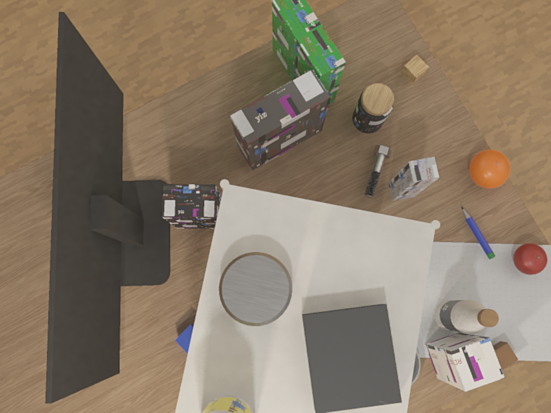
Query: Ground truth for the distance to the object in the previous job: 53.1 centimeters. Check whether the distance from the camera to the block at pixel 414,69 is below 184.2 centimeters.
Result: yes
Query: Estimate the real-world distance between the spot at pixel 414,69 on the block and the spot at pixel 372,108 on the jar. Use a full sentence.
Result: The segment joining the spot at pixel 414,69 on the block and the spot at pixel 372,108 on the jar has a length of 18.5 centimeters.
